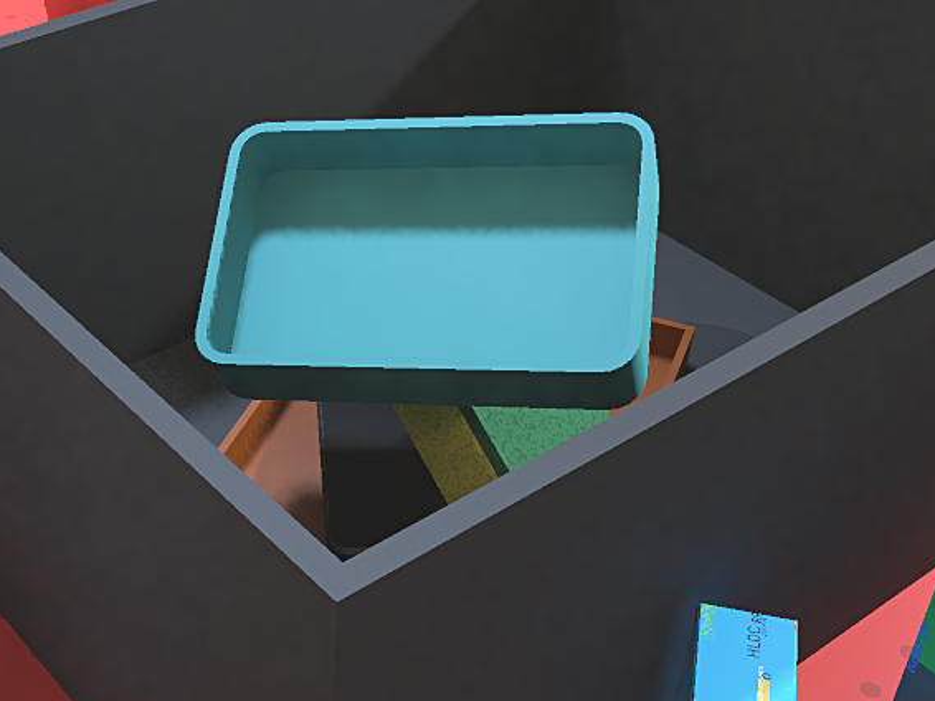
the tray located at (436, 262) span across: 0.1 meters.
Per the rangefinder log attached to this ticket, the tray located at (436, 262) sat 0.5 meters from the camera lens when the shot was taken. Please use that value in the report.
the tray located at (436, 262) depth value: 0.5 meters.
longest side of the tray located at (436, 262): 0.137 meters.
